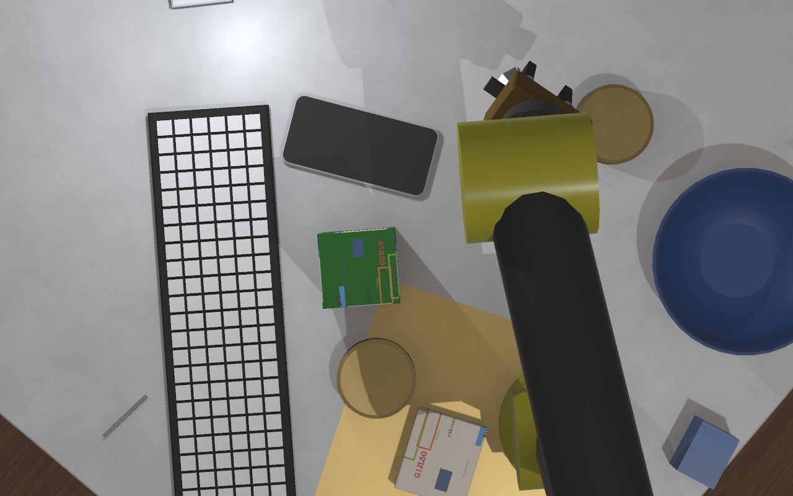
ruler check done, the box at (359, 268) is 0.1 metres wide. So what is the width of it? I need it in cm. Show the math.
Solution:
Physical size ≈ 10.0 cm (your figure)
Answer: 10.0 cm
